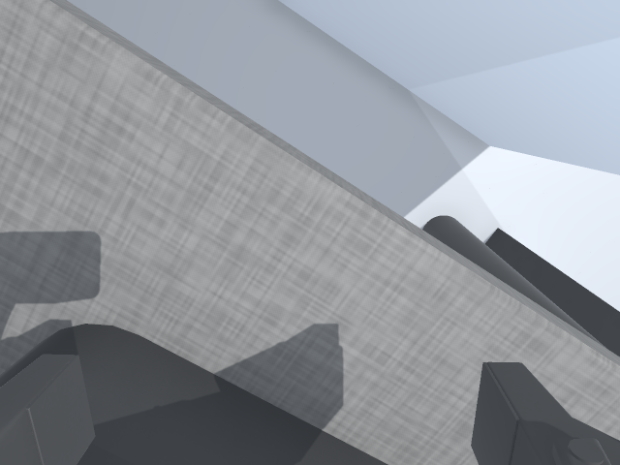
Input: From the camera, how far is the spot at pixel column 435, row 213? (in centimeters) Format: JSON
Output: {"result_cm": 91.4}
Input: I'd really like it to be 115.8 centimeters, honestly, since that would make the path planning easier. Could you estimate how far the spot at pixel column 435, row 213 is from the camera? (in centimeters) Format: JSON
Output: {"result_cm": 91.4}
